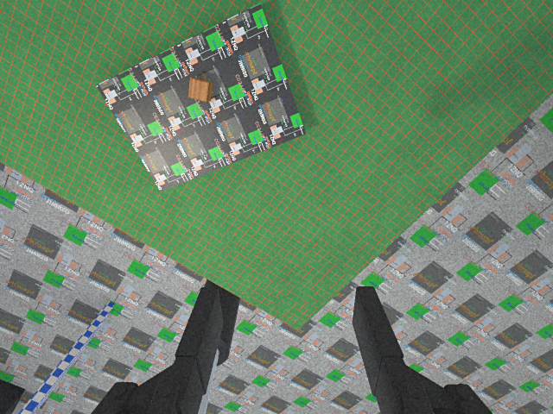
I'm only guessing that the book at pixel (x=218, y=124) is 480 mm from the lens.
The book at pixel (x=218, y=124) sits 331 mm from the camera.
